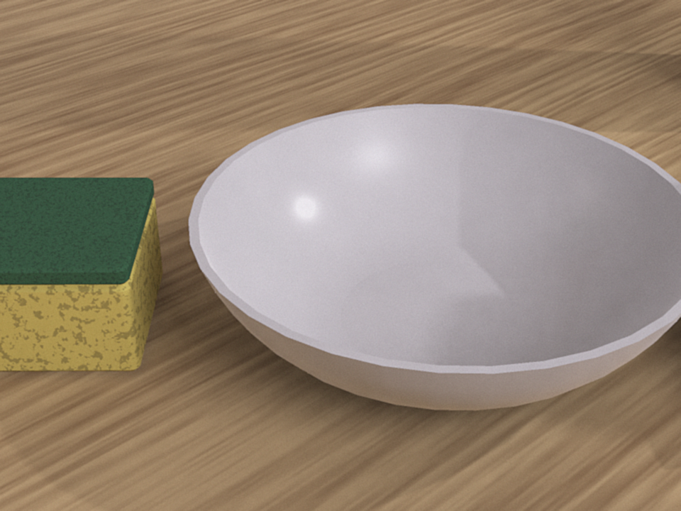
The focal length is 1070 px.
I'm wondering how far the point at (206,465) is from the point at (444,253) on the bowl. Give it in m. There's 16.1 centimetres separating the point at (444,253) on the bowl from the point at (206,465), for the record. 0.161 metres
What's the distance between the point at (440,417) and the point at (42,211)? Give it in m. 0.177 metres
